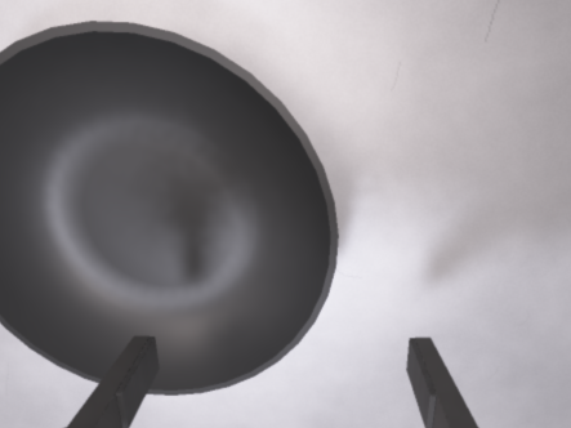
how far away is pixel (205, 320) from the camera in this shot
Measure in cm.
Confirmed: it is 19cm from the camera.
19cm
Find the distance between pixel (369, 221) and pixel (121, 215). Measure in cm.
10cm
